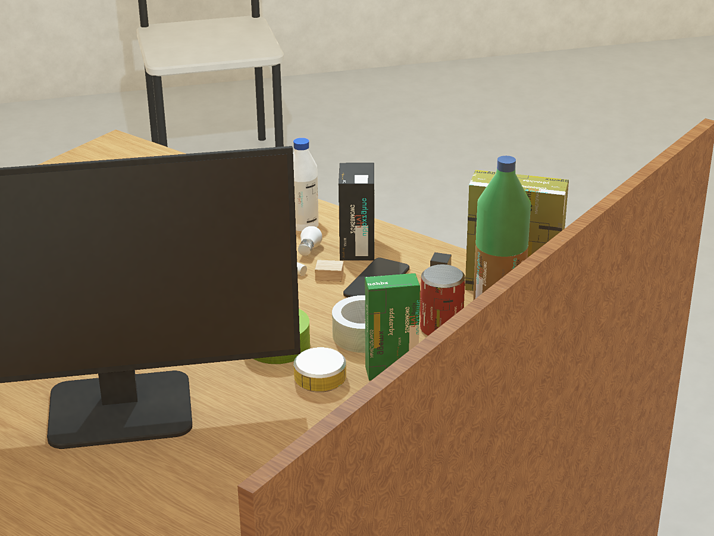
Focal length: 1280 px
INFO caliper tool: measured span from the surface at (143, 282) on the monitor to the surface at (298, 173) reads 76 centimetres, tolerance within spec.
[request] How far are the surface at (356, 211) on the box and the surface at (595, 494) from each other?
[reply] 81 centimetres
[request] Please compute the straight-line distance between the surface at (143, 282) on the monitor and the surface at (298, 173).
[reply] 76 centimetres
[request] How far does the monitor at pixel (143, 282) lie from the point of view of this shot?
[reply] 230 centimetres
